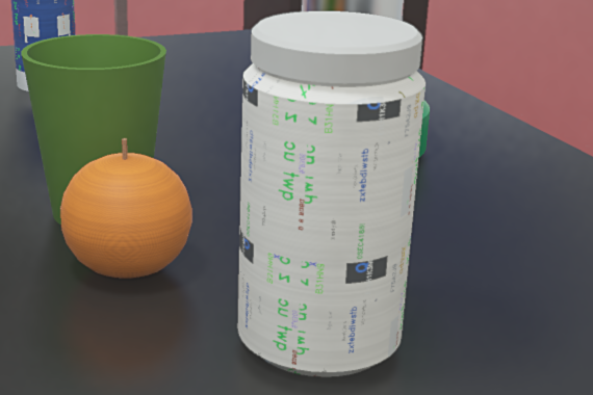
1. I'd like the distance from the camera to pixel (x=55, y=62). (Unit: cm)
approximately 57.4 cm
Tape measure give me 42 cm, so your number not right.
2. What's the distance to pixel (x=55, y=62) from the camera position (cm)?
42 cm
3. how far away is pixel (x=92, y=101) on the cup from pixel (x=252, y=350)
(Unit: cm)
approximately 12.2 cm
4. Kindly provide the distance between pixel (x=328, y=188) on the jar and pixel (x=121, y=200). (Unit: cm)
approximately 9.1 cm
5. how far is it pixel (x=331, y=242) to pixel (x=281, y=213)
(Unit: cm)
approximately 1.7 cm
